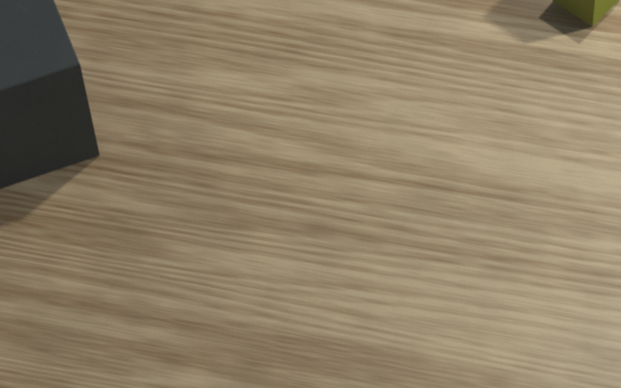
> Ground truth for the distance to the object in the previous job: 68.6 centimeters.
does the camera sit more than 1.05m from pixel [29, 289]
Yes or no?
yes
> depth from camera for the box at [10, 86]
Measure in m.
1.41
